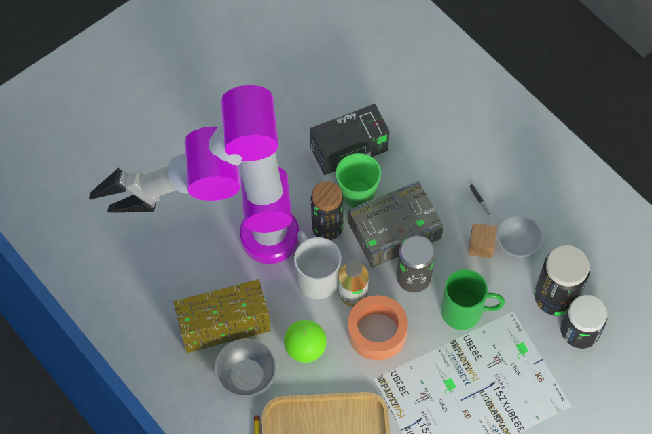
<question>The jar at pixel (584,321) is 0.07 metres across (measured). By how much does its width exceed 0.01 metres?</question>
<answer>0.06 metres.</answer>
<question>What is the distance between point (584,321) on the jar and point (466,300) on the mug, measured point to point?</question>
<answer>0.23 metres.</answer>
